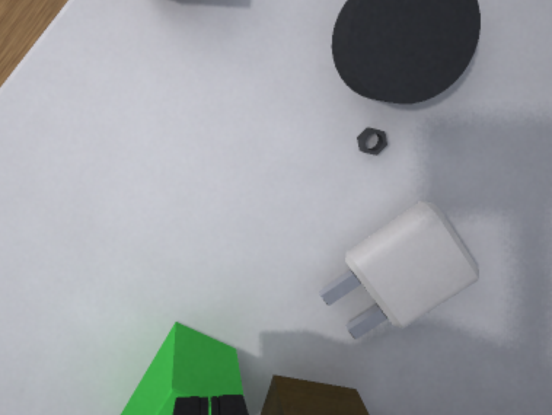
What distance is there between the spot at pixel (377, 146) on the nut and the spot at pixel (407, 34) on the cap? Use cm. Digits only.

4.4

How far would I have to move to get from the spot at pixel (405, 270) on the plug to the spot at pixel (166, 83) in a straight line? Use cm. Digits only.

12.2

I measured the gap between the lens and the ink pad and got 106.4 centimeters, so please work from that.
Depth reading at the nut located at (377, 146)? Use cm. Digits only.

18.5

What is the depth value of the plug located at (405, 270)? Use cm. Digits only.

19.2

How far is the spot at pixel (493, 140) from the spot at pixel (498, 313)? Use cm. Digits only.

8.3

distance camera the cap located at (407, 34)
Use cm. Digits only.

15.8

